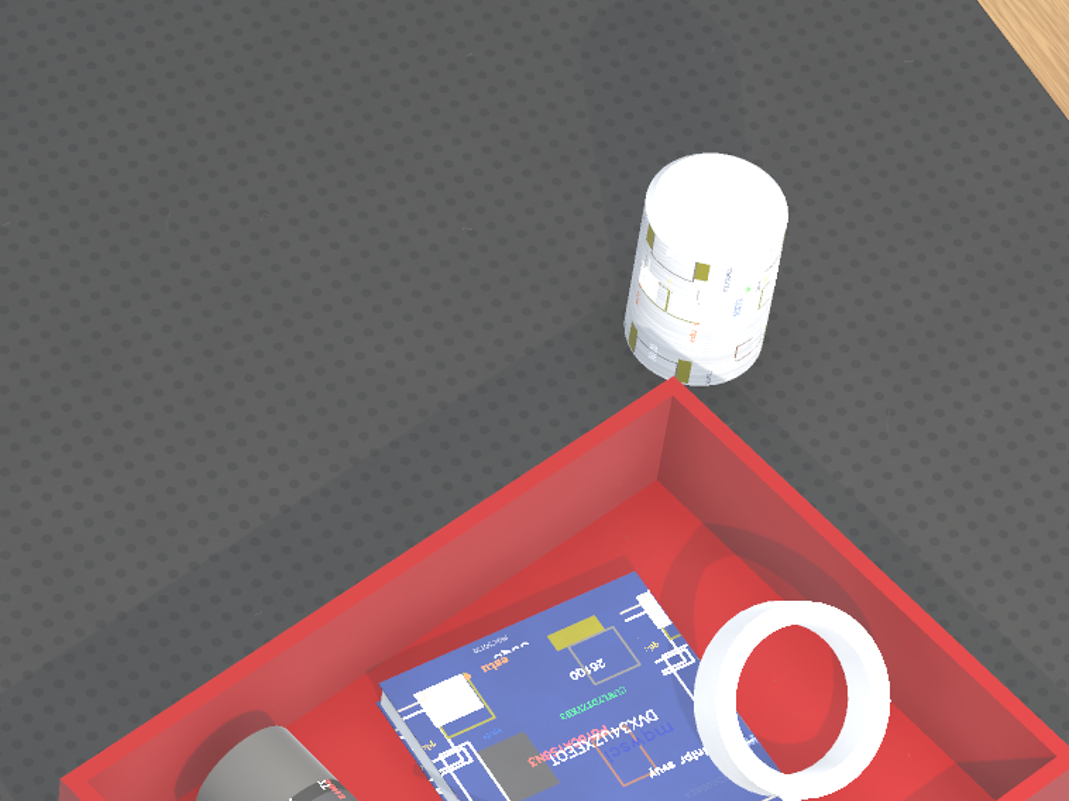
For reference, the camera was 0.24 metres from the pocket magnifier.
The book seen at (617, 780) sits 3.1 metres from the camera.
